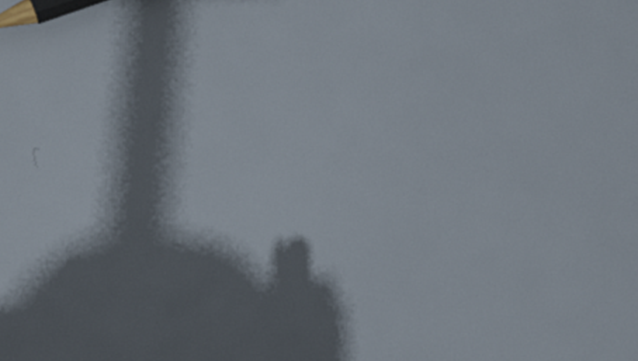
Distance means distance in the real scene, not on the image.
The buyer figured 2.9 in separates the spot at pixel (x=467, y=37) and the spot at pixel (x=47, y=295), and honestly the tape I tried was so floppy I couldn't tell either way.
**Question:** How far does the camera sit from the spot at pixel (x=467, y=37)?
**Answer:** approximately 9.6 in

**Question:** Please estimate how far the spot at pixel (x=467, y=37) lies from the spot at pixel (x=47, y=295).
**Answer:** approximately 6.1 in

